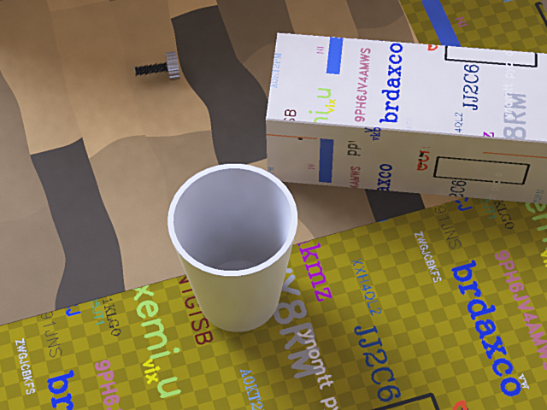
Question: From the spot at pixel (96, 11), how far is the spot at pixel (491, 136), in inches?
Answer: about 12.1 in

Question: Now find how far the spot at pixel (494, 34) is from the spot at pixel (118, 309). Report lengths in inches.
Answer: about 12.8 in

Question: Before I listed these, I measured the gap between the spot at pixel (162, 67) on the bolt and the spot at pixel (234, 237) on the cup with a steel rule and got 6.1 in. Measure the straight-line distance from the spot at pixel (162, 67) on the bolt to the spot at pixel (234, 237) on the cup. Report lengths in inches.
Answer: 6.1 in

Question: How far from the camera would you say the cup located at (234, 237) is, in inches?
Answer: about 30.9 in

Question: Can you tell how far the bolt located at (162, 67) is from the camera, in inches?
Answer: about 34.4 in

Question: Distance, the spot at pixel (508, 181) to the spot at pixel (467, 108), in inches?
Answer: about 2.4 in

